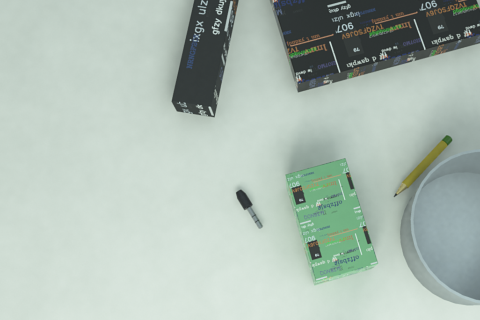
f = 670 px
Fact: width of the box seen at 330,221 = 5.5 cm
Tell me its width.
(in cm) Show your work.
Actual span: about 5.5 cm (given)
No estimate is needed, so the answer is 5.5 cm.
